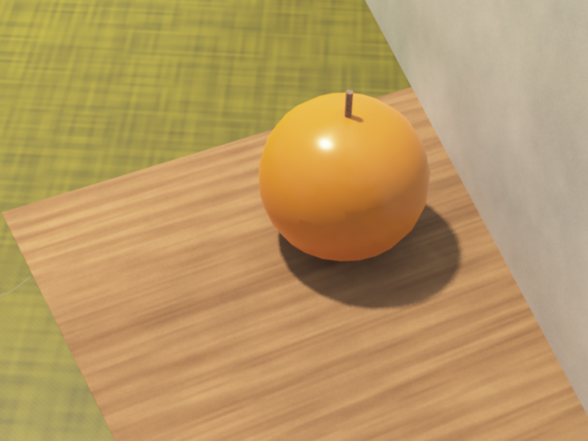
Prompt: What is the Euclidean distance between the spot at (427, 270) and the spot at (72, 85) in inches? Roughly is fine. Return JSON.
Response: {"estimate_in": 7}

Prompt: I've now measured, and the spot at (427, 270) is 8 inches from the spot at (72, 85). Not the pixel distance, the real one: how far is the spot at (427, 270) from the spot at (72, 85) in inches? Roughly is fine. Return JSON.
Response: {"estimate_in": 8}

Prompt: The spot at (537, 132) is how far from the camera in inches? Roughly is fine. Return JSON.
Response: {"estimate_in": 19}

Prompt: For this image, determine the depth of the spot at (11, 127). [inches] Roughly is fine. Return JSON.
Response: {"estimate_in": 23}

